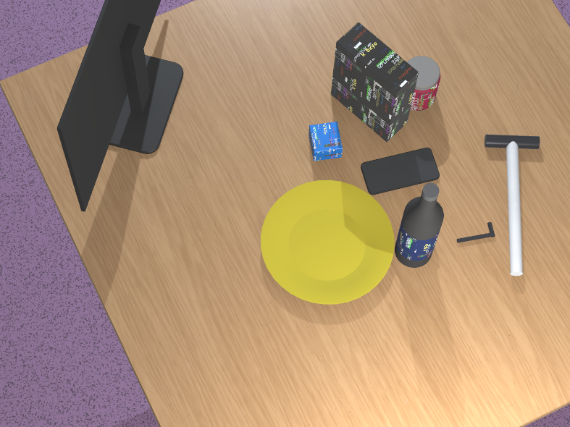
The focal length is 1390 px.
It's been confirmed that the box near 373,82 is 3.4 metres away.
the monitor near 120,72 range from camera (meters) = 3.38
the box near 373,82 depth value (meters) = 3.4
